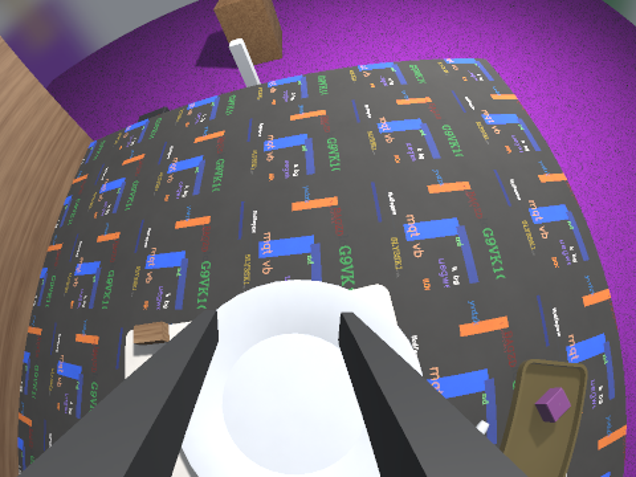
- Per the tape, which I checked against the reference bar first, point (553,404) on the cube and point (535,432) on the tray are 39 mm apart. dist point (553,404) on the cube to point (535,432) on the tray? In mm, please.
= 39
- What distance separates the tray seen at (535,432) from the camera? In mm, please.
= 210
